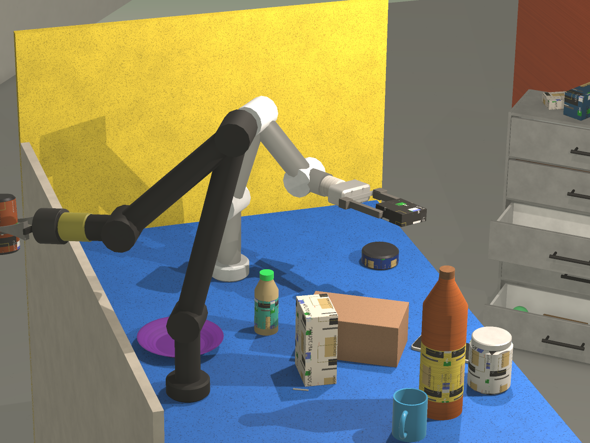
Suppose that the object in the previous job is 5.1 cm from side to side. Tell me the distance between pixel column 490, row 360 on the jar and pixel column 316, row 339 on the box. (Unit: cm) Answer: 35 cm
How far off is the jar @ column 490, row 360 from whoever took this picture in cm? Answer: 399 cm
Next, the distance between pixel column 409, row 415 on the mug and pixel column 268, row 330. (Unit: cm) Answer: 51 cm
